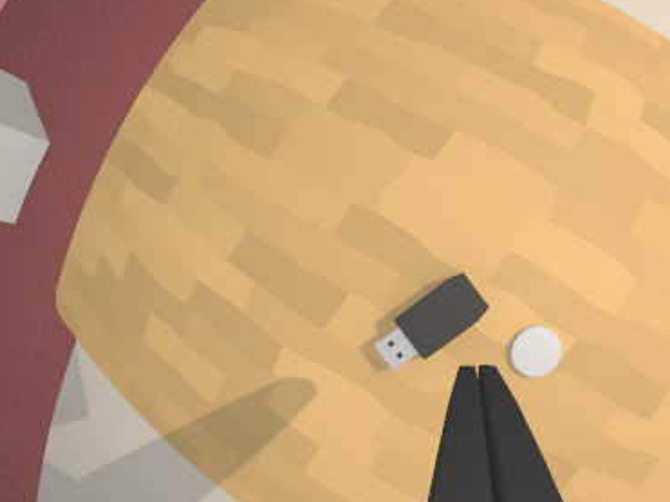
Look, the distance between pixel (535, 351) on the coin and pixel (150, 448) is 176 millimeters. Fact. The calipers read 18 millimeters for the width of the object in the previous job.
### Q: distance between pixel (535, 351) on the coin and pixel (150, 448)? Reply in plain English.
The distance from pixel (535, 351) on the coin to pixel (150, 448) is 176 millimeters.

